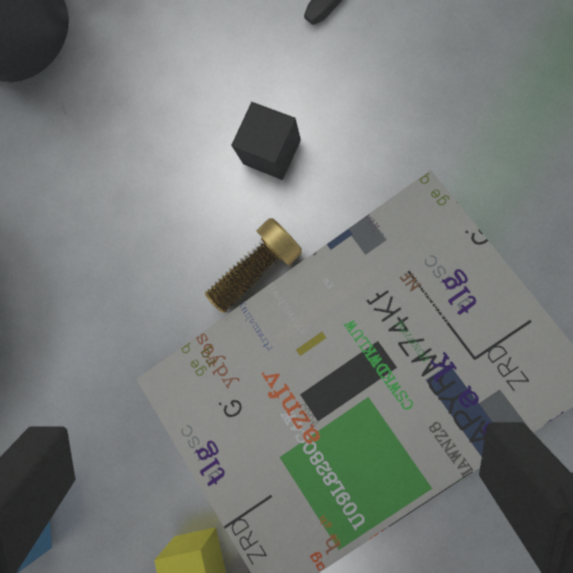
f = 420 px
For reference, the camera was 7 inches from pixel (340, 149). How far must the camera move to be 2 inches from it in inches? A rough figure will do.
5 inches
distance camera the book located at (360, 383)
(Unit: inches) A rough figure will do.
6 inches
